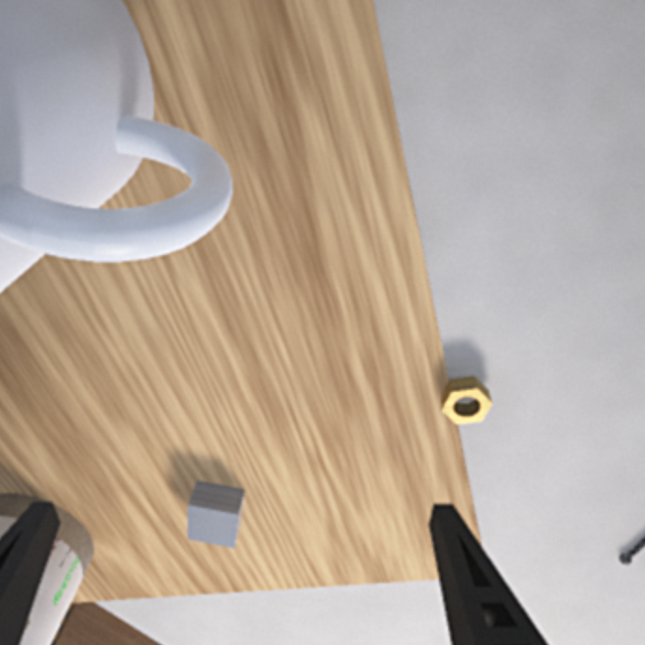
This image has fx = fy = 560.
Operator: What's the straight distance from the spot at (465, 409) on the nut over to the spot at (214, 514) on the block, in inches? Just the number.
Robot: 4.8
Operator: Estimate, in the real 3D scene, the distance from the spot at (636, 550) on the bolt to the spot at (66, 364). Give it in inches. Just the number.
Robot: 10.5
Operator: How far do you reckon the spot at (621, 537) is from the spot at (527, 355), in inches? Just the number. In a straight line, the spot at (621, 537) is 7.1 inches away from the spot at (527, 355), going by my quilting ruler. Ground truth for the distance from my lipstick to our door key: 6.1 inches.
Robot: 7.1
